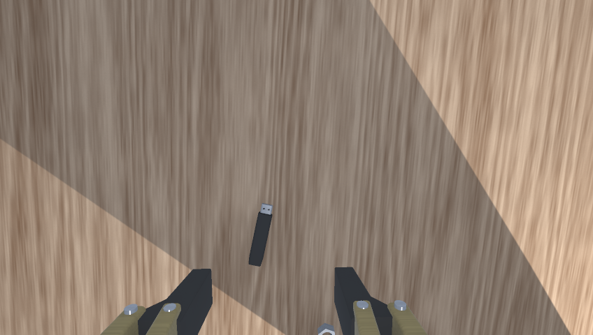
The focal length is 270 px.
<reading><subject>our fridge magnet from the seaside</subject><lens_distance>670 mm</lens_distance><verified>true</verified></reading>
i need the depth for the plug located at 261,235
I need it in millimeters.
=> Close to 198mm.
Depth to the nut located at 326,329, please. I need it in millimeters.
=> The nut located at 326,329 sits about 207mm away.
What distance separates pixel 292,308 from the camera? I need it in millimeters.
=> It's 212mm away.
